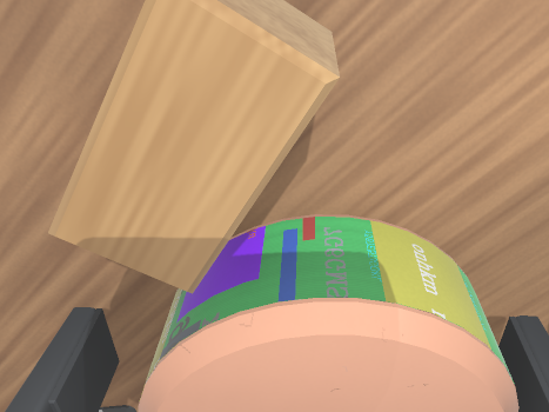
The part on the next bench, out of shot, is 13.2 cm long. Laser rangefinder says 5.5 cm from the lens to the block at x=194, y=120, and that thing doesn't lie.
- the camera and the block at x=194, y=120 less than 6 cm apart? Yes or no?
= Yes
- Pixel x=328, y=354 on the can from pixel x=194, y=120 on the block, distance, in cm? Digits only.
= 4
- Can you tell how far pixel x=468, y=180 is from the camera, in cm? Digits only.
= 8.5
